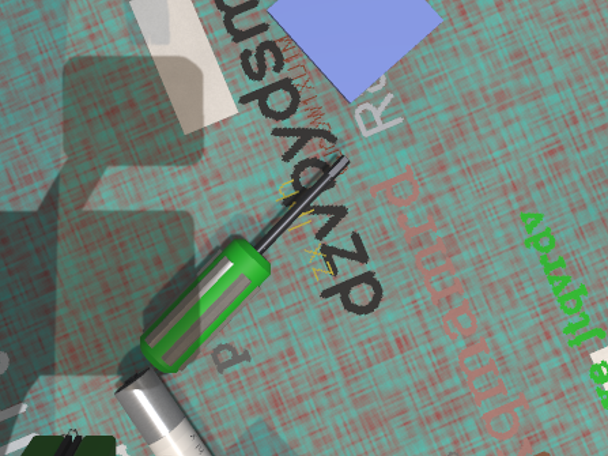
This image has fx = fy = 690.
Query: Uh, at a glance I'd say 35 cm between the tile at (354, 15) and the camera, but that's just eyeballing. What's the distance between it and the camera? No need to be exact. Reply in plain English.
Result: Its depth is about 29 cm.
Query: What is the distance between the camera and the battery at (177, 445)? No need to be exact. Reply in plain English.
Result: I'd estimate 28 cm.
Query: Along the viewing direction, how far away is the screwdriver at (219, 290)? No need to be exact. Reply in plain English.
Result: It's about 27 cm away.
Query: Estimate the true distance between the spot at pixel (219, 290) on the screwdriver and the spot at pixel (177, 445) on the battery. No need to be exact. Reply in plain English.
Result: I get 6 cm.
